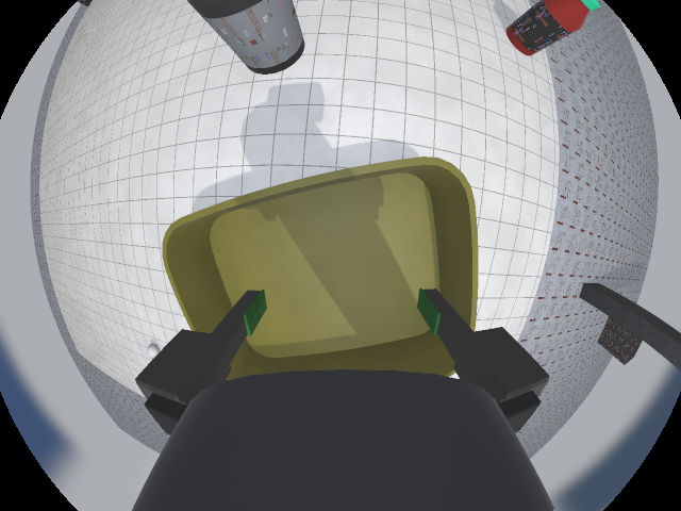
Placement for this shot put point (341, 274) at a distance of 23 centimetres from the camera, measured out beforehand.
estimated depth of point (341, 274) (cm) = 23
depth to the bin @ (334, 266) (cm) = 22.8
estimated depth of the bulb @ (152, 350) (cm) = 25.7
